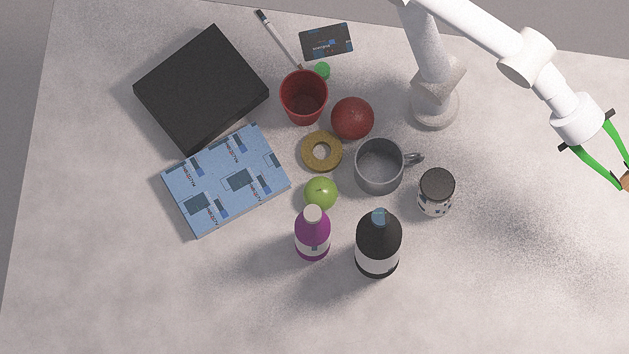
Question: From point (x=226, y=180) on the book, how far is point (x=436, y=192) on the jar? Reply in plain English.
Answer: Around 0.36 metres.

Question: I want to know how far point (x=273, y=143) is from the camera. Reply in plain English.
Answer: Its depth is about 5.26 metres.

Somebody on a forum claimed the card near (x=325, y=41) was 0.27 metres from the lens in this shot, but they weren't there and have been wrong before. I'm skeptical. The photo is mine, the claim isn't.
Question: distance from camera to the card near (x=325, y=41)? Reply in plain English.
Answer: It's roughly 5.3 metres from the lens.

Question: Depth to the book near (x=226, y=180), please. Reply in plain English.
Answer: Depth: 5.21 metres.

